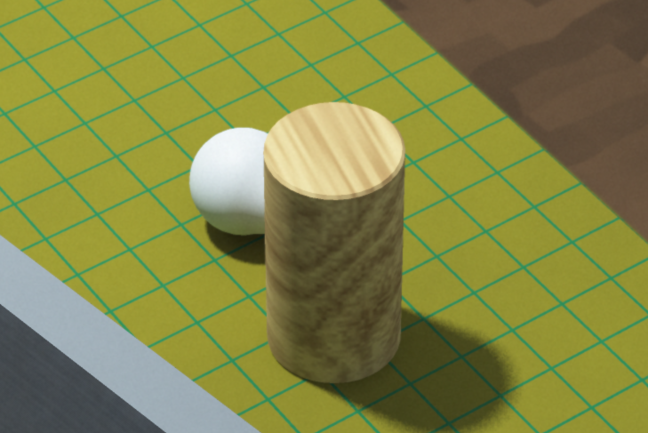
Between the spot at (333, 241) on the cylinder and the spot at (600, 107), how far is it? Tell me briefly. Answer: The distance is about 135.4 cm.
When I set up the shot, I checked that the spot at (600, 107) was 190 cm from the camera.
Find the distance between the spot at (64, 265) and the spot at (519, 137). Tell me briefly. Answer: Straight line: 12 cm.
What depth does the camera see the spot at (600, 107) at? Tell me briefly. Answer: 190 cm from the camera.
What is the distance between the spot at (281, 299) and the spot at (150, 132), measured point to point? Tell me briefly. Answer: 9 cm
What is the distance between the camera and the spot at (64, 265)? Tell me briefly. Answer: Depth: 72.2 cm.
